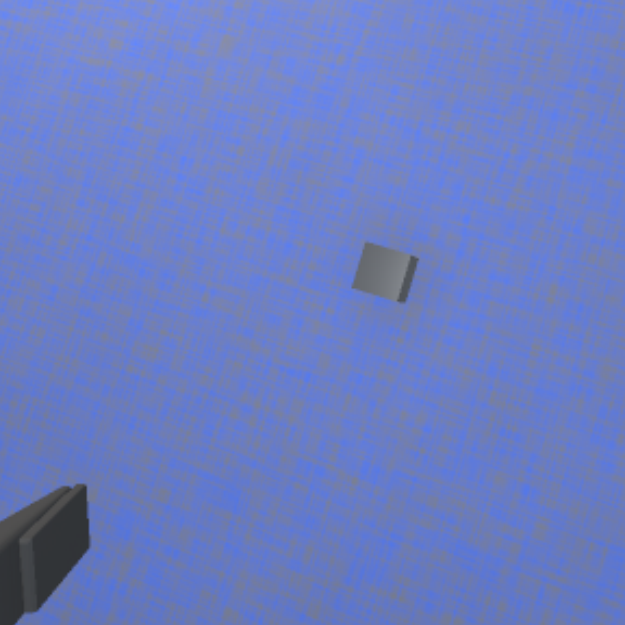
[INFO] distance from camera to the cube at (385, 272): 0.36 m
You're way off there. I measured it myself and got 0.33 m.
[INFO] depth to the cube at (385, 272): 0.33 m
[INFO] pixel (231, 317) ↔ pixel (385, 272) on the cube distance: 0.1 m
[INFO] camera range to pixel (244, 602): 0.38 m
